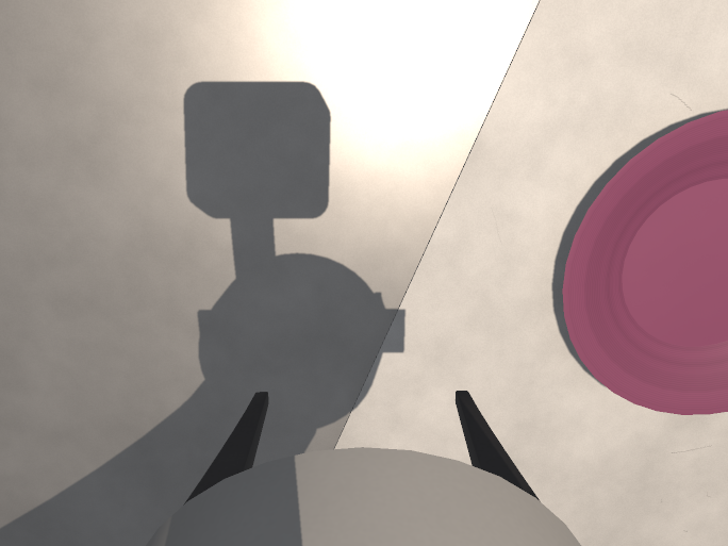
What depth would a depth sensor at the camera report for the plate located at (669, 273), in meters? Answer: ~0.318 m.
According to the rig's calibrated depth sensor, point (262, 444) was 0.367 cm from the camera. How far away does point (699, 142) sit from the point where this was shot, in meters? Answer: ~0.282 m.
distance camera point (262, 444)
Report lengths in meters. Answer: 0.367 cm can't be right. It looks like about 0.367 m.
